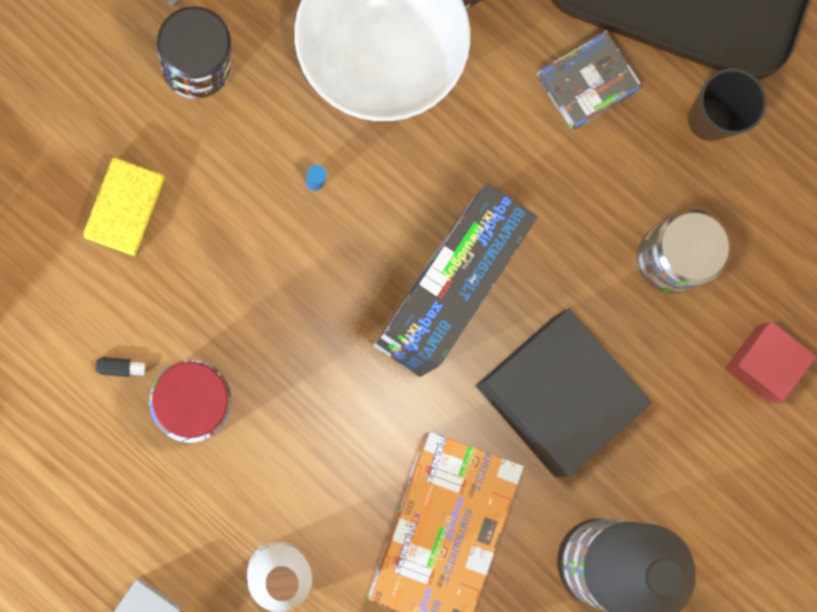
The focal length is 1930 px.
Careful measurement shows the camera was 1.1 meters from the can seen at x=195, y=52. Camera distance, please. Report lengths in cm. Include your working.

Distance = 110.0 cm (from the question)
Answer: 110.0 cm
